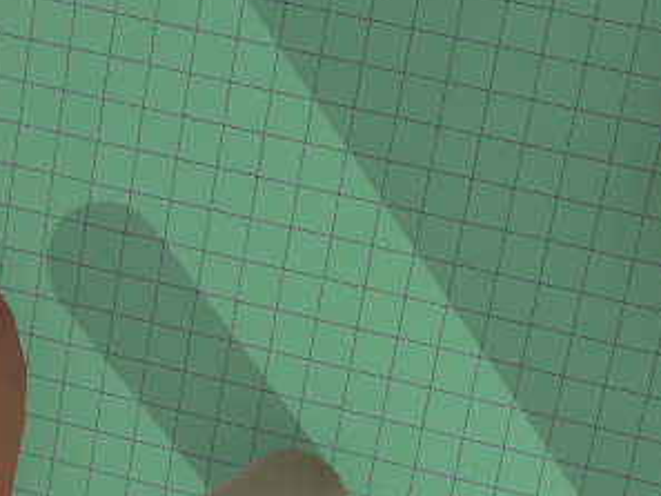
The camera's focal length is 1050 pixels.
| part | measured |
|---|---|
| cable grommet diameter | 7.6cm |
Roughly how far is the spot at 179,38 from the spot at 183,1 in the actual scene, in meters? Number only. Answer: 0.011
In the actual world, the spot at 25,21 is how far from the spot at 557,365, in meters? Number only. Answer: 0.19
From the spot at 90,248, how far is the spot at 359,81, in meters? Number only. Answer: 0.099
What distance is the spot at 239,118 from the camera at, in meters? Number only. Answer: 0.328
